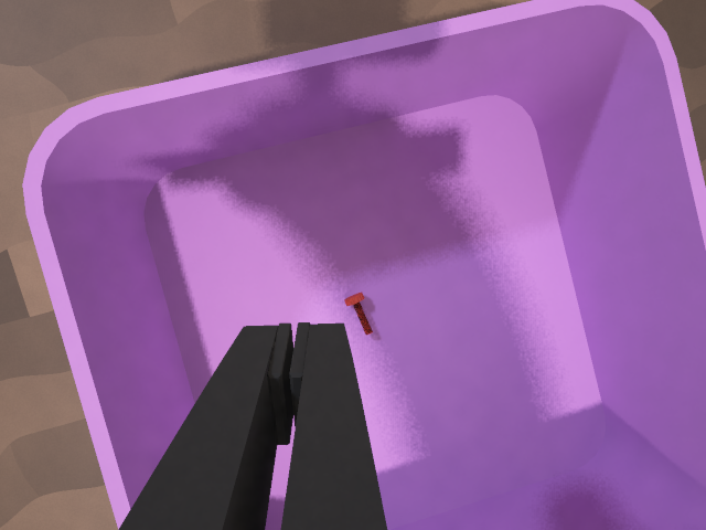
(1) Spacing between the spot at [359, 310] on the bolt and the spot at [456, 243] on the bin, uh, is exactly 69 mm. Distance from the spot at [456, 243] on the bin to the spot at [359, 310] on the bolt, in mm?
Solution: 69 mm.
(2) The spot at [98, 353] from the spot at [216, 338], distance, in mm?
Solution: About 93 mm.
